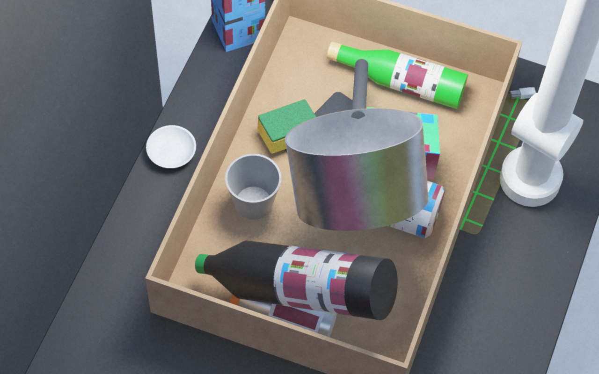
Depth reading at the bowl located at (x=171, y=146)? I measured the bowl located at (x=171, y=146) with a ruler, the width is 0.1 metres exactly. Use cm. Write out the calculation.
Real size: about 10.0 cm (as stated)
Endpoints: (146, 146), (195, 146)
Size in pixels = 195 - 146 = 49 px
Focal length: about 1470 px
Depth = focal length * real size / size in pixels = 1470 * 10.0 / 49 = 300.0 cm
